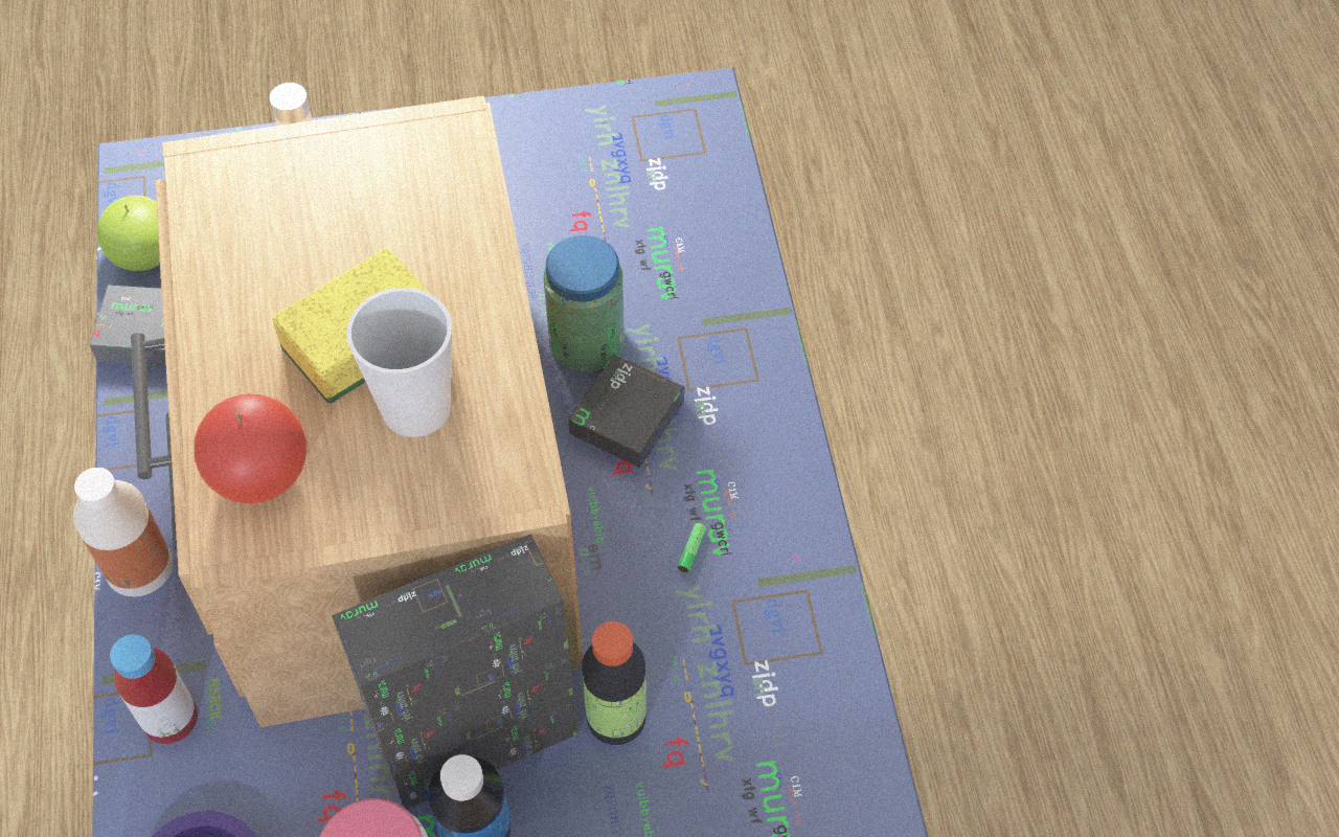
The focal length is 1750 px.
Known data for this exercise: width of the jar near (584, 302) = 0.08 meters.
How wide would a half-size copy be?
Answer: 0.04 meters
